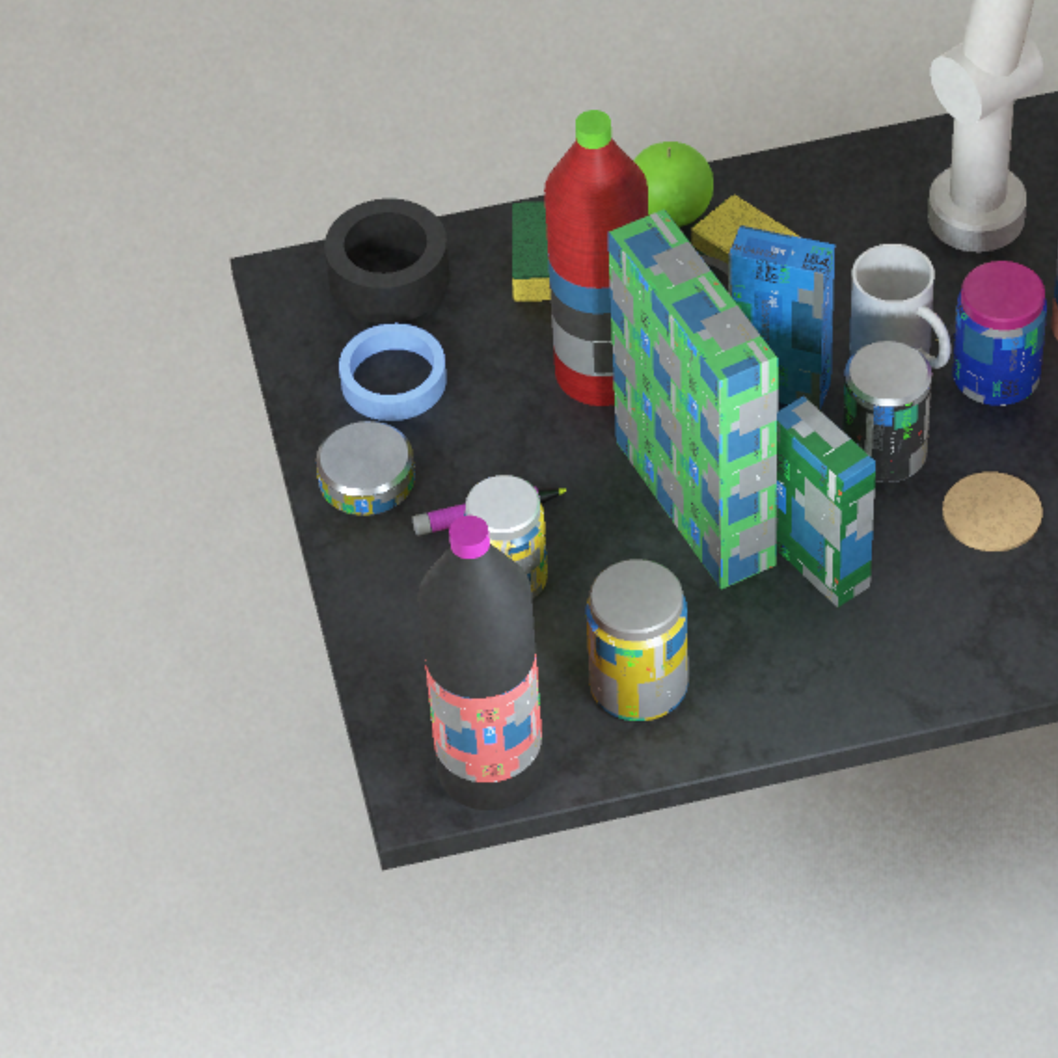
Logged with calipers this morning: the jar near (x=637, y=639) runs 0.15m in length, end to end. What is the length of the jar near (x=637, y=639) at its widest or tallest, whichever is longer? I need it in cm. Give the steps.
Physical size ~ 15.0 cm, as given
There's nothing to calculate: the length is 15.0 cm.
